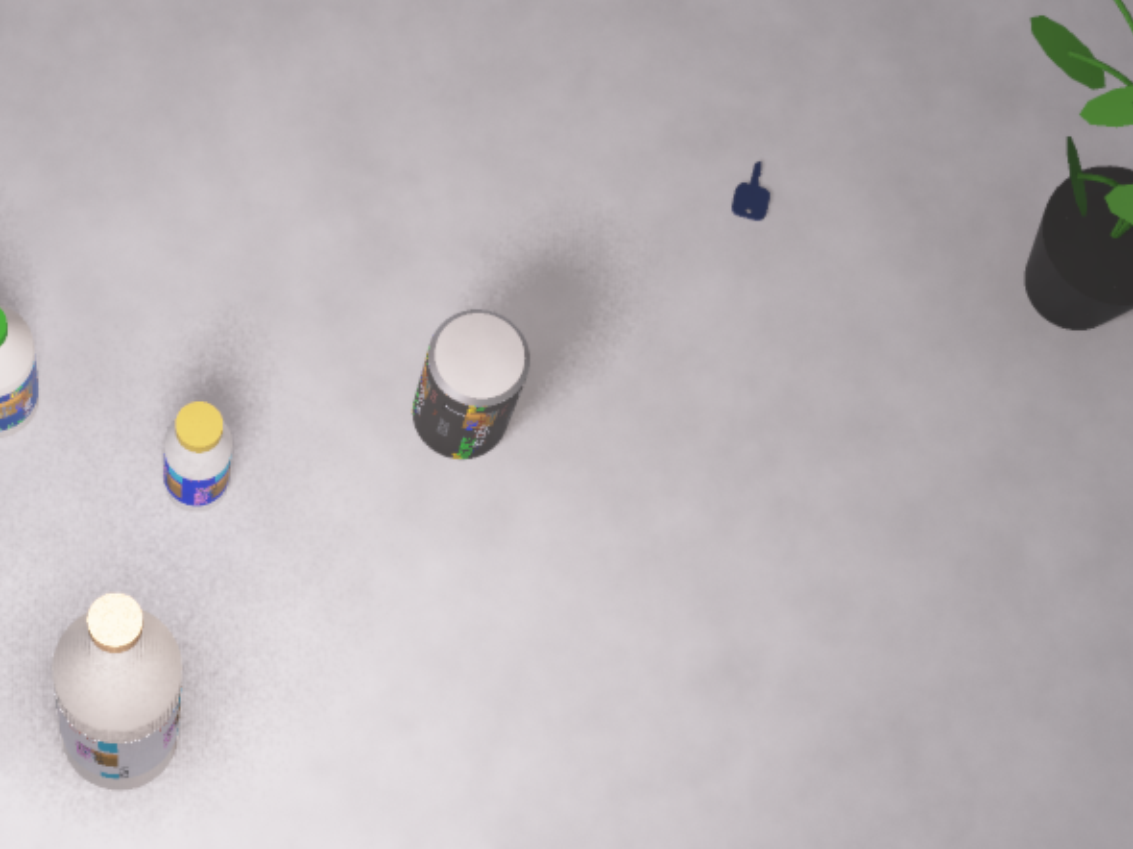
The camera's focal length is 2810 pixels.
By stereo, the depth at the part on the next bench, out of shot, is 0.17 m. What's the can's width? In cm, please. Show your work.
Depth ≈ 179.7 cm
Opposite edges: (423, 369), (518, 400)
Size in the image = √((518 - 423)² + (400 - 369)²) = 100 px
True size = depth · size in the image / focal length = 179.7 · 100 / 2810 = 6.4 cm
